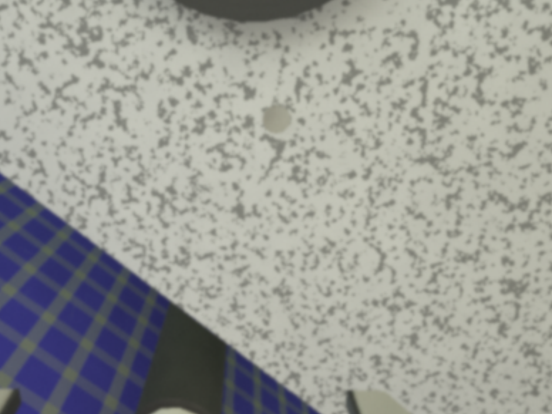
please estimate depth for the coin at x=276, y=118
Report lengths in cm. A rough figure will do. Roughly 38 cm.
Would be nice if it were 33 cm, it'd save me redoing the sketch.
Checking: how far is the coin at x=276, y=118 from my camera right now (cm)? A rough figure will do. Roughly 38 cm.
